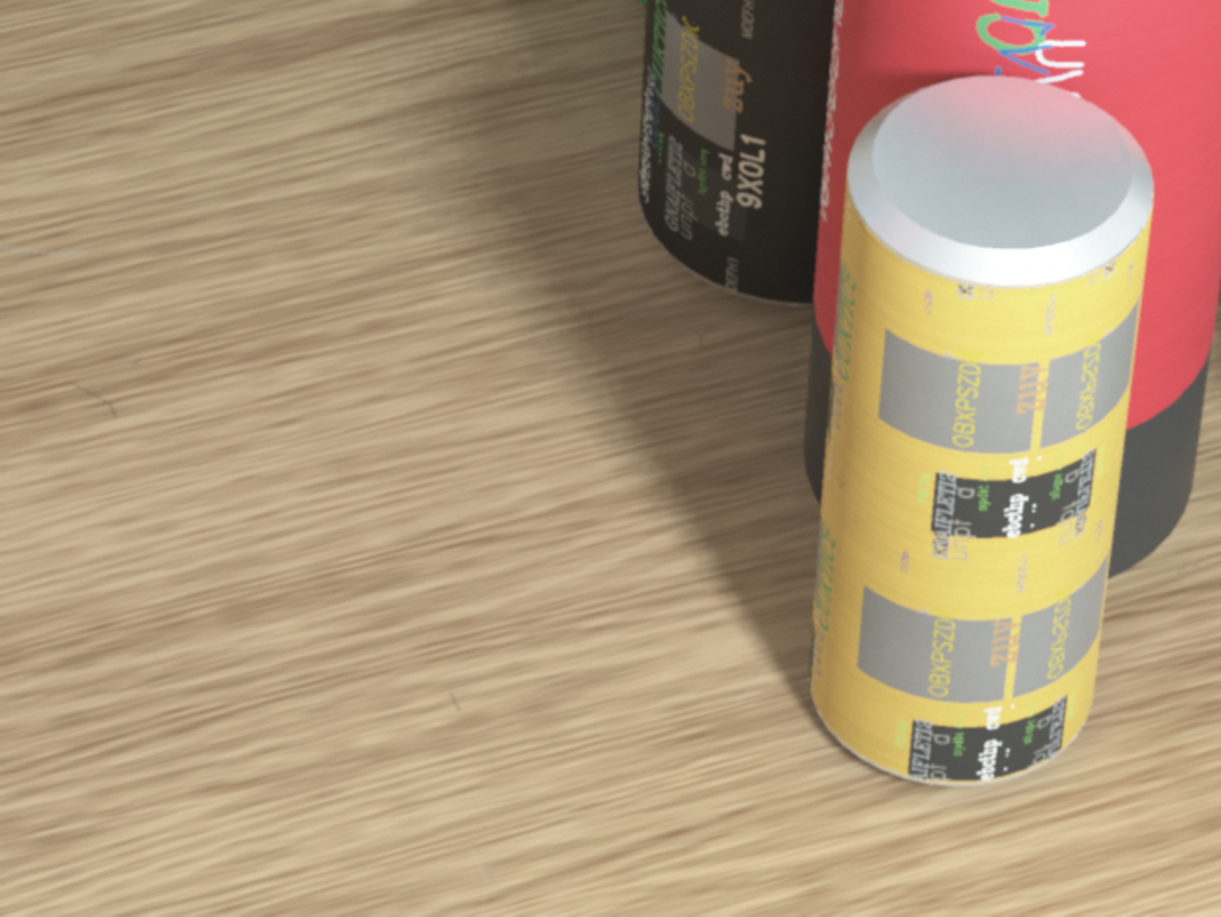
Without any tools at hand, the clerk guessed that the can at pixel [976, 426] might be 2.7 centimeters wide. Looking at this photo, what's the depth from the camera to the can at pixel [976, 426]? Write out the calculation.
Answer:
Real span ≈ 5.2 cm
Edge pixels: (829, 414), (1123, 447)
Span in the image = sqrt((1123 - 829)^2 + (447 - 414)^2) = 296 px
Focal length ≈ 6420 px
Depth = focal length * real span / span in the image = 6420 * 5.2 / 296 = 112.8 cm
